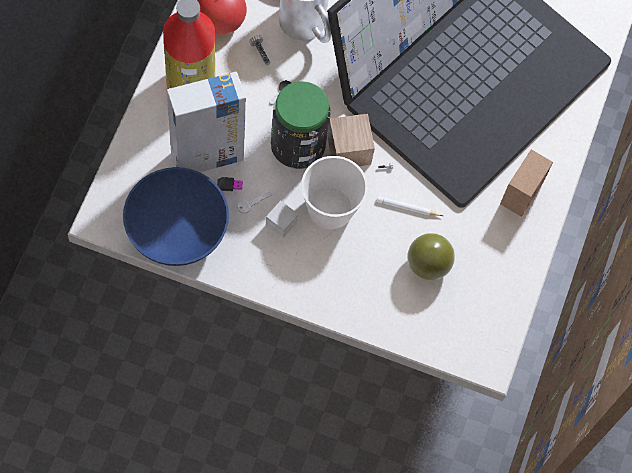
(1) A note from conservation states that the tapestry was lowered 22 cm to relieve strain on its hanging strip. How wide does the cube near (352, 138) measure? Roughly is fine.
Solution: 6 cm
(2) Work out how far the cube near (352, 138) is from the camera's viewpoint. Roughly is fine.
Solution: 211 cm
